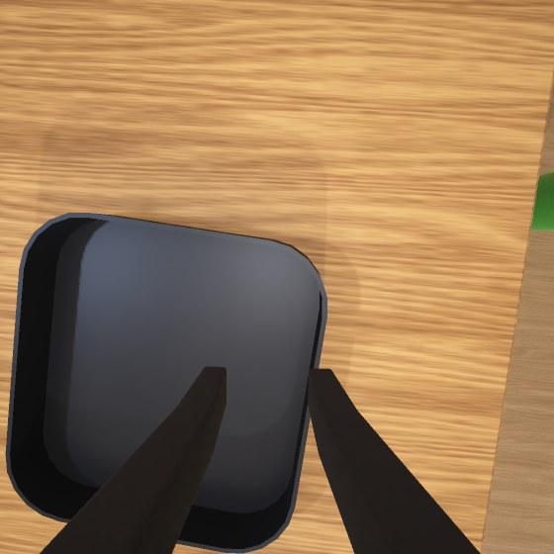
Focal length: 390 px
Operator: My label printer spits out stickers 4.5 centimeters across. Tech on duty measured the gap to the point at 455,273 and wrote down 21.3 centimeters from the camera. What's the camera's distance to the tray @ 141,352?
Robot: roughly 22.5 centimeters
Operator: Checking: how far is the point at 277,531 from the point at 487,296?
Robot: roughly 16.8 centimeters
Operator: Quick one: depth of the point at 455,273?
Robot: 21.3 centimeters
